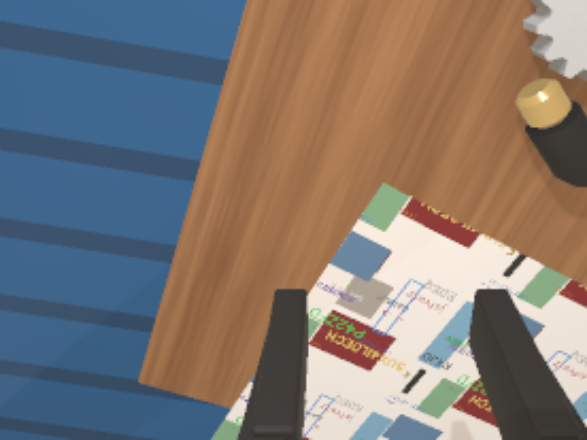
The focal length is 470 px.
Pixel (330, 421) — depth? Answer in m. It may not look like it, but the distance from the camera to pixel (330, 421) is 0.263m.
0.263m from the camera.
